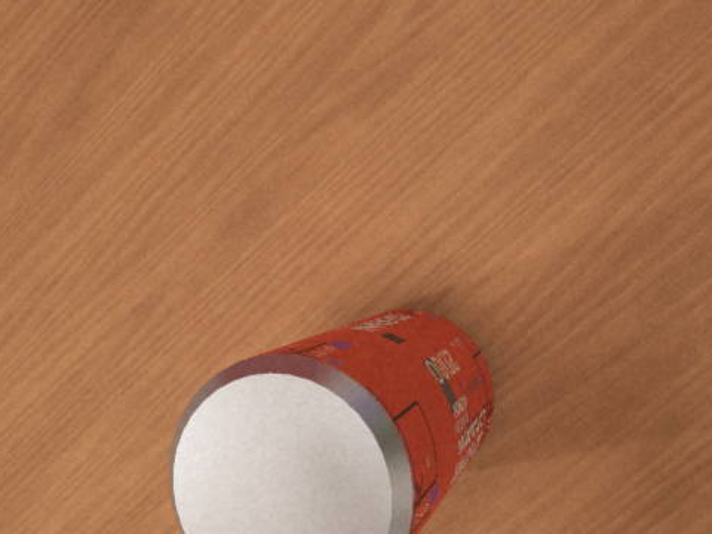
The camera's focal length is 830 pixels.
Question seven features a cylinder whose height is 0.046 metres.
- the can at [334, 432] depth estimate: 0.198 metres.
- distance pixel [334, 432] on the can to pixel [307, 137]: 0.158 metres.
